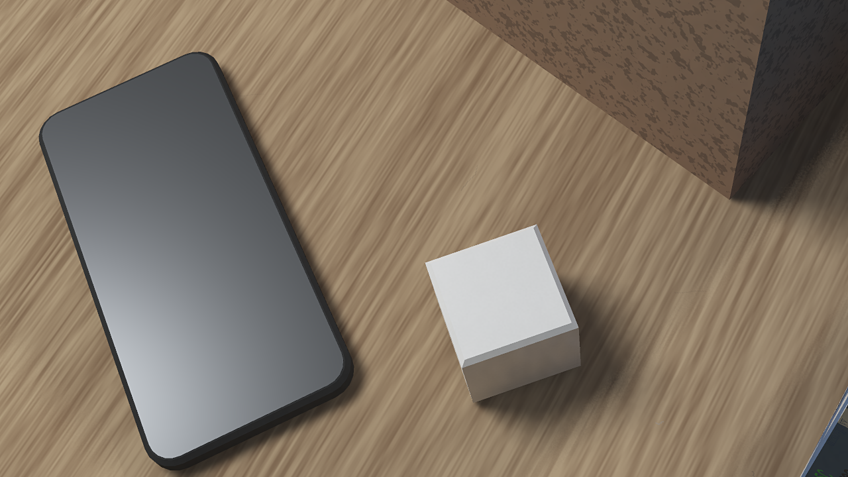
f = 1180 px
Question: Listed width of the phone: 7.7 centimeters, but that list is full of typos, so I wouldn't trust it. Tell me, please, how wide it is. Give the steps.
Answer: Distance from the camera: about 38.3 cm
Opposite edges: (94, 302), (287, 215)
Apparent size = sqrt((287 - 94)^2 + (302 - 215)^2) = 212 px
Actual size = distance from the camera * apparent size / focal length = 38.3 * 212 / 1180 = 6.9 cm
